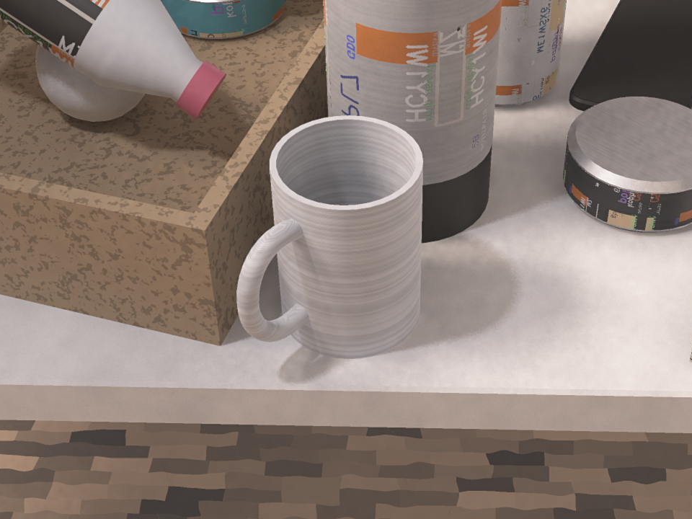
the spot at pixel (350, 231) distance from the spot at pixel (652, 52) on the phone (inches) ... 12.7
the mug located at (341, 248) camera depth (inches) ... 21.6
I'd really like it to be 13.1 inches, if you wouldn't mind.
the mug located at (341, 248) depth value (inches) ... 21.6
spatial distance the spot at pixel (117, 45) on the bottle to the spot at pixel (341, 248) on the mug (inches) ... 7.2
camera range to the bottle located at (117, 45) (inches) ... 25.3
